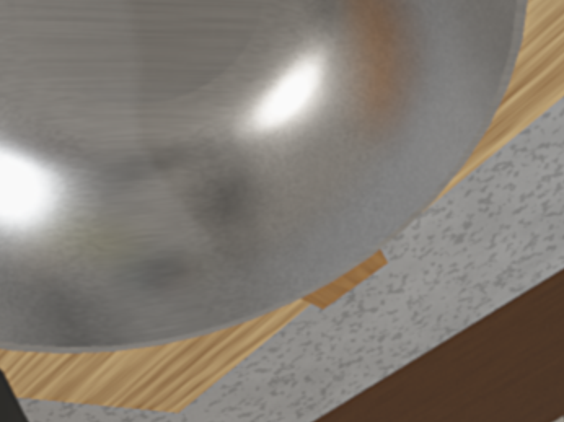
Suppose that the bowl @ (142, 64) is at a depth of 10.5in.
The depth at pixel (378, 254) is 14in.
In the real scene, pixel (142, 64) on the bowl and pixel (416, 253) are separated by 10.1in, point to point.
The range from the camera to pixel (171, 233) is 11.7in.
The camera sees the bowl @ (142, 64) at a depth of 10.5in.
